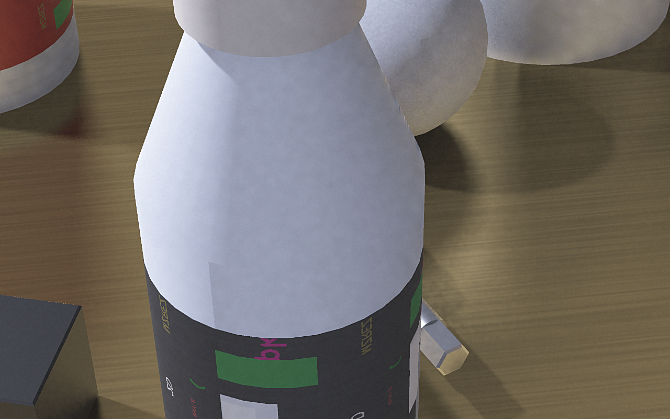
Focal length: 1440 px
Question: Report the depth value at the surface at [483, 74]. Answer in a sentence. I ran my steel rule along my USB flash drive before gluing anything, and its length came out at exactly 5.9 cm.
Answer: The depth is 45 cm.

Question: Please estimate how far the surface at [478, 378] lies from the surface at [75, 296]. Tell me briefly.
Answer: Straight line: 10.7 cm.

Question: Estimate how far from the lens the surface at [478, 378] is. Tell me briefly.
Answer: 35.4 cm from the camera.

